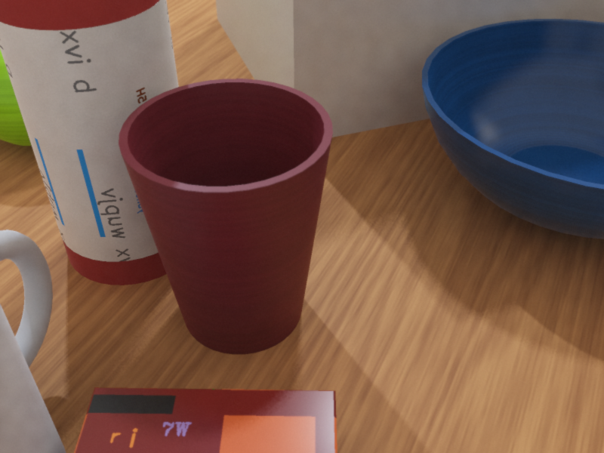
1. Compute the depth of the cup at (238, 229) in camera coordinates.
8.3 inches.
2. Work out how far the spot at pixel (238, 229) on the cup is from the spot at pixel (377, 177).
6.5 inches.
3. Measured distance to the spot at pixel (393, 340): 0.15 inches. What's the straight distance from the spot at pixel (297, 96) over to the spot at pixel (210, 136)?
1.7 inches.
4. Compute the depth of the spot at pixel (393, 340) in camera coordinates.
0.15 inches can't be right. It looks like about 10.7 inches.
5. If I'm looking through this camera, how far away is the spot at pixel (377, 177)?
14.2 inches.
